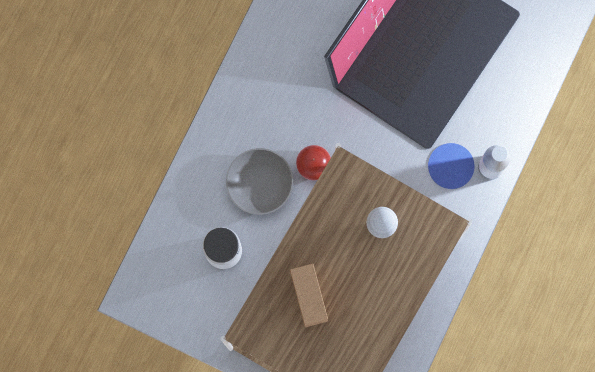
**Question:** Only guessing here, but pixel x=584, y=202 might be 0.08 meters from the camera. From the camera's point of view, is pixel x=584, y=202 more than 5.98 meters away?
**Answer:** no

